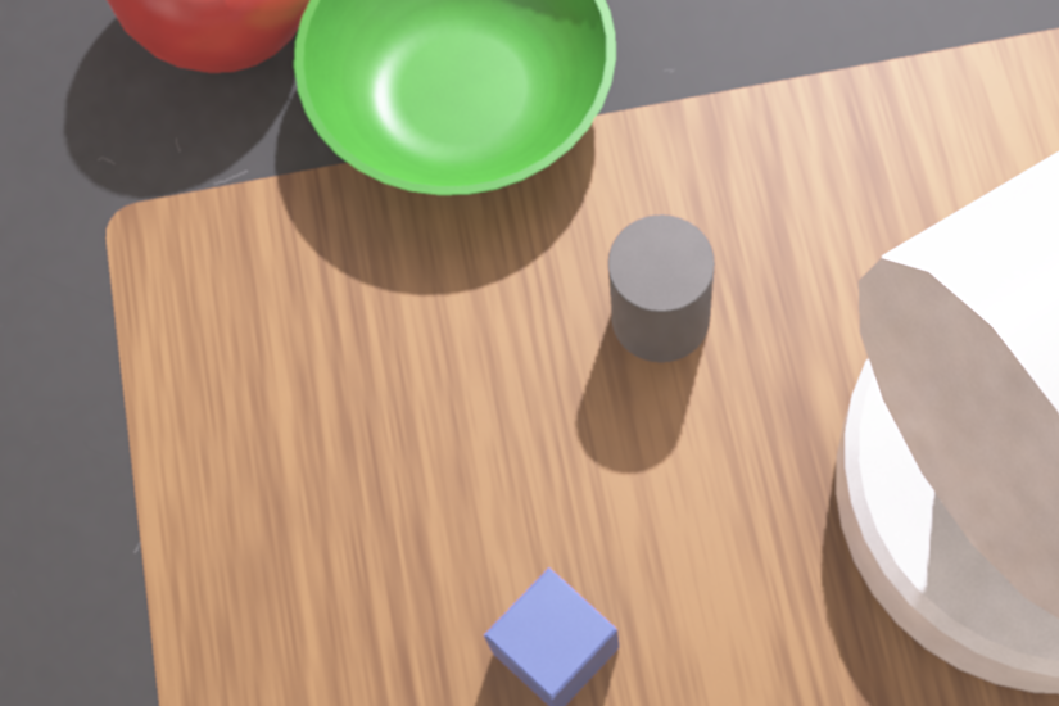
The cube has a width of 3.2 cm.
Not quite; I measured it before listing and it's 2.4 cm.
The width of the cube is 2.4 cm.
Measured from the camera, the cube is 35.1 cm away.
